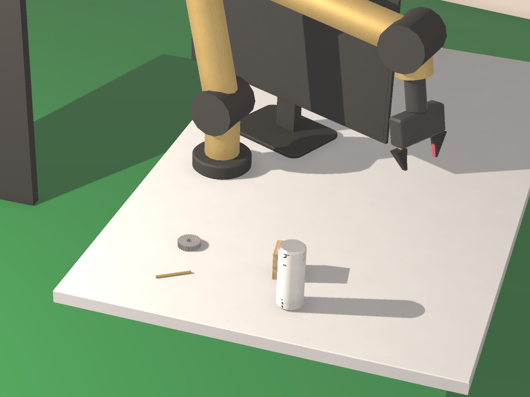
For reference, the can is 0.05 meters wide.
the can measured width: 0.05 meters
